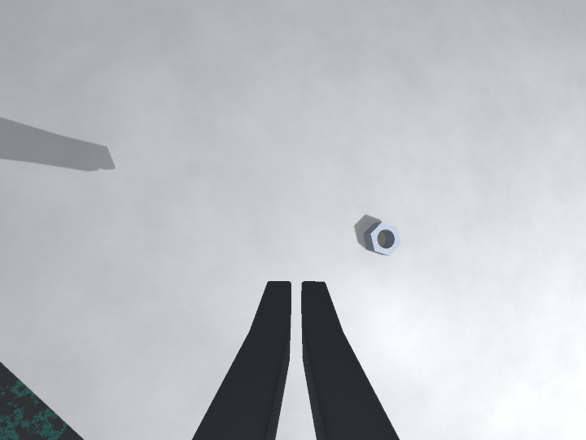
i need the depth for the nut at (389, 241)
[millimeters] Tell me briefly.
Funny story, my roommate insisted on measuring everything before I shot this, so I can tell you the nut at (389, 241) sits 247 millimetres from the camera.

It's 247 millimetres, as stated.

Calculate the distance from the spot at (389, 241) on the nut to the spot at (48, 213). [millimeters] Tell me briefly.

Straight line: 301 millimetres.

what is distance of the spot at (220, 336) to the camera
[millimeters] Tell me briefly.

The camera is 217 millimetres from the spot at (220, 336).

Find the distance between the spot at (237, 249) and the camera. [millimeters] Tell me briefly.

Depth: 224 millimetres.

